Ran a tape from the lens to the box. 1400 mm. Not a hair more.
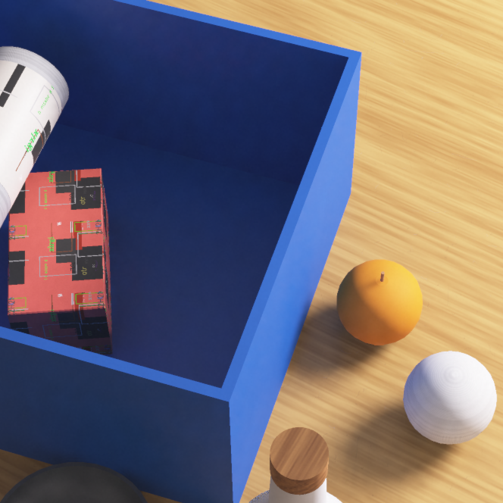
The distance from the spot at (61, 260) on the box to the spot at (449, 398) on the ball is 373 mm.
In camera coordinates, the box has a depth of 1400 mm.
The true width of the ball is 82 mm.
